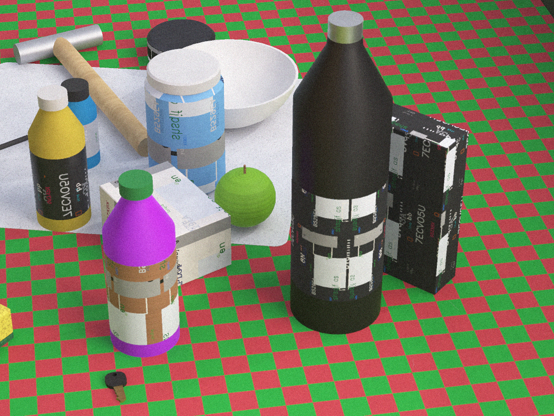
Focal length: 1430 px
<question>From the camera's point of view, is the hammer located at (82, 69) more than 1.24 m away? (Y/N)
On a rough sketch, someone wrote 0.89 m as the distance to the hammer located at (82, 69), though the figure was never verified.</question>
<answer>Y</answer>
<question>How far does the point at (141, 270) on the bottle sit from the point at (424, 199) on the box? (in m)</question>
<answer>That's roughly 0.28 m.</answer>
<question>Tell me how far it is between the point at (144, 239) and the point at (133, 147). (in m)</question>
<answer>Estimated: 0.36 m.</answer>
